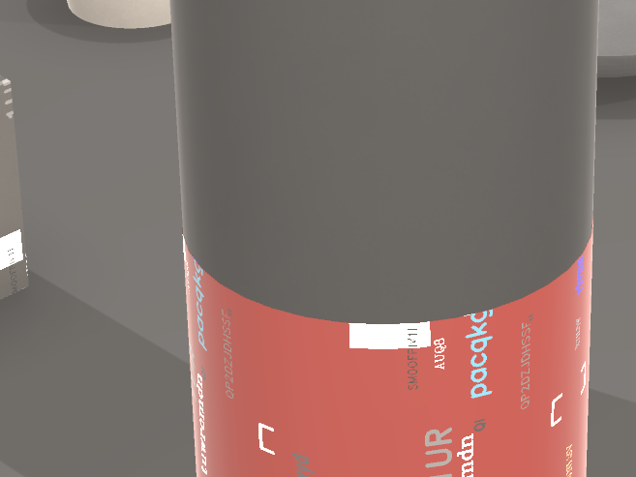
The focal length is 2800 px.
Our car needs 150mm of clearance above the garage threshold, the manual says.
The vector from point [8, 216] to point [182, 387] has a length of 83mm.
